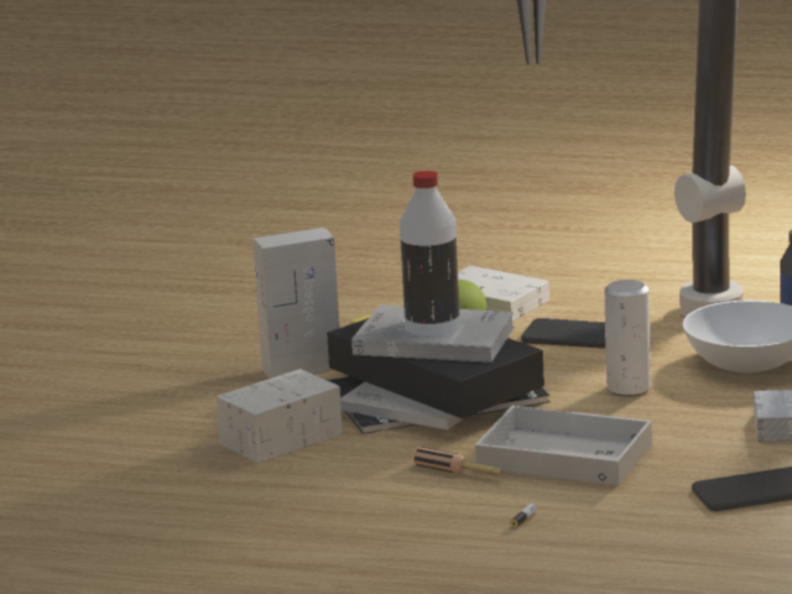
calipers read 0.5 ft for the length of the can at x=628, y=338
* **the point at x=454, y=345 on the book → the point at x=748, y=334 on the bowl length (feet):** 1.5
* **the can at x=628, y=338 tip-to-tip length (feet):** 0.5
